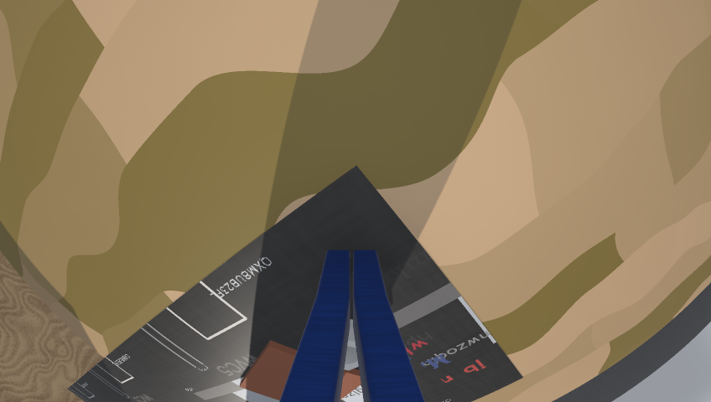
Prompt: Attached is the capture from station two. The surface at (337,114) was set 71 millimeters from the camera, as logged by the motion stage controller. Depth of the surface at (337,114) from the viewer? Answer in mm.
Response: Using the given value, 71 millimeters.

